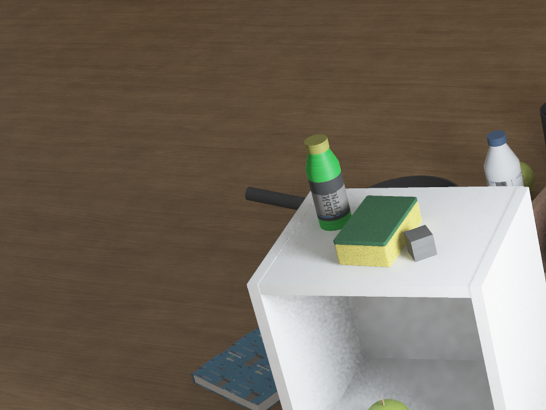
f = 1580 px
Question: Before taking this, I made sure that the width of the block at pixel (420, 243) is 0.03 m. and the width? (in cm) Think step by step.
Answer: True span: about 3.0 cm, as given
So the width is 3.0 cm.
